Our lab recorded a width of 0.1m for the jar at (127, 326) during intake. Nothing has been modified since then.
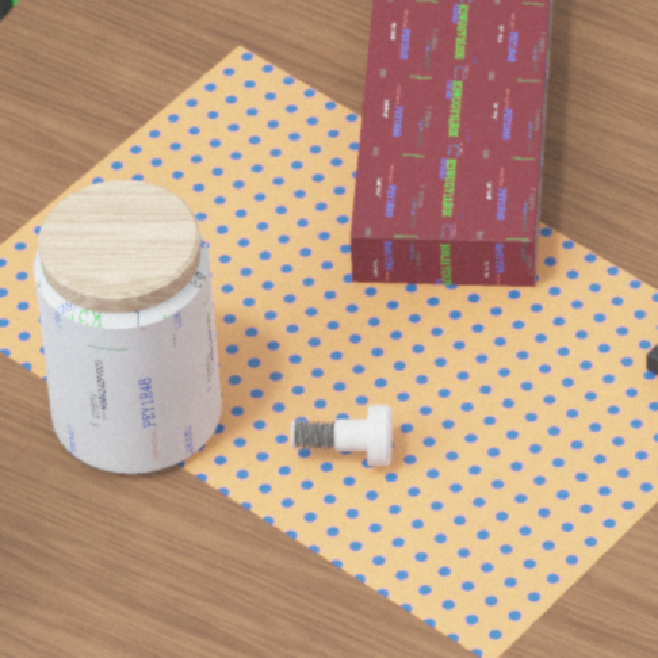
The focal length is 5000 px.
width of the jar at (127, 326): 0.1m
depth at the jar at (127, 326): 2.91m
